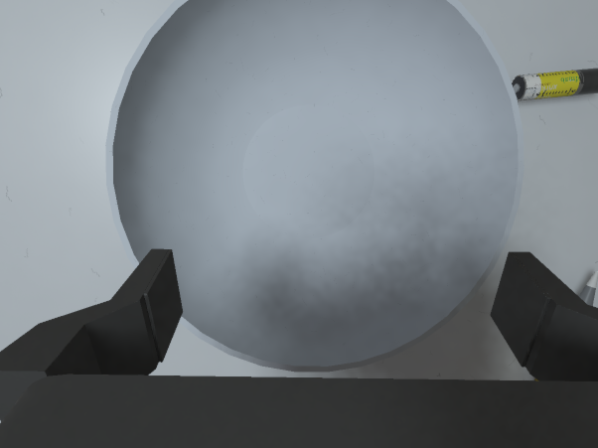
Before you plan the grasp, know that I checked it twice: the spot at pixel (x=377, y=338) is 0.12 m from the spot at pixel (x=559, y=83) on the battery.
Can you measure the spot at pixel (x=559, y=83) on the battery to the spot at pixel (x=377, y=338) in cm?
12
